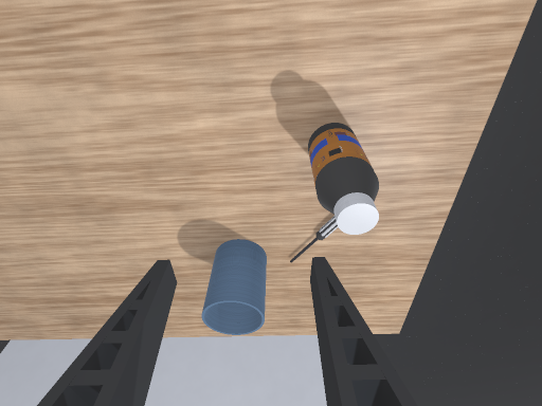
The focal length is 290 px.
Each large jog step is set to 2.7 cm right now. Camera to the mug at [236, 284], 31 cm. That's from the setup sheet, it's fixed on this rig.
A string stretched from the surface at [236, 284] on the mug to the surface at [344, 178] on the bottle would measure 17.5 cm.
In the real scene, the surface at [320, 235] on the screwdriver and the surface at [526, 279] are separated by 163.7 cm, point to point.
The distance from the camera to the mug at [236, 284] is 31 cm.
